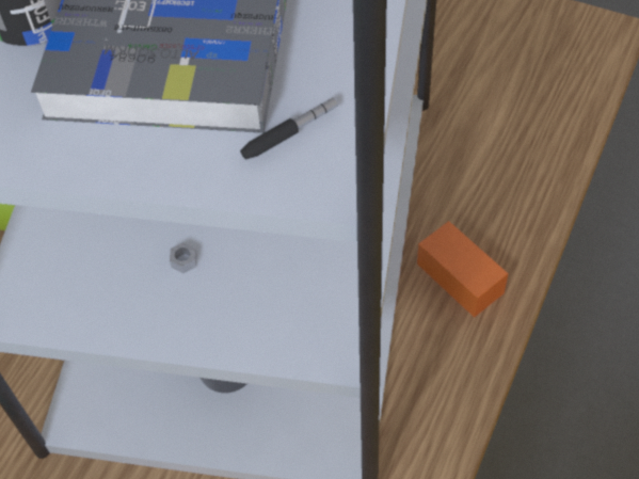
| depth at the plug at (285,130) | 60.1 cm |
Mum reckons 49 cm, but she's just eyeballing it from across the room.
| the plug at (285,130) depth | 60.1 cm |
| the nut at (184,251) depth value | 80.9 cm |
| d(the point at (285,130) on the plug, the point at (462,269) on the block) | 44.8 cm |
